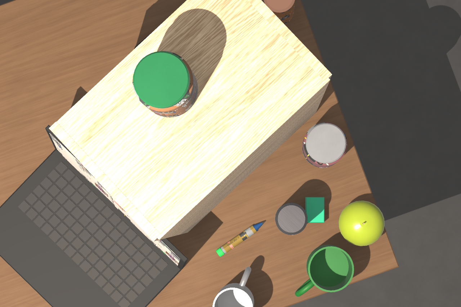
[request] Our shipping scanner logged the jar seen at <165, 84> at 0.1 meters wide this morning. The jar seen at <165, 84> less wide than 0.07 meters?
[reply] No
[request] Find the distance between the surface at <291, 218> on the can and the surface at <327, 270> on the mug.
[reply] 0.23 meters
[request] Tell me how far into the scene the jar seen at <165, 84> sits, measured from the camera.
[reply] 1.78 meters
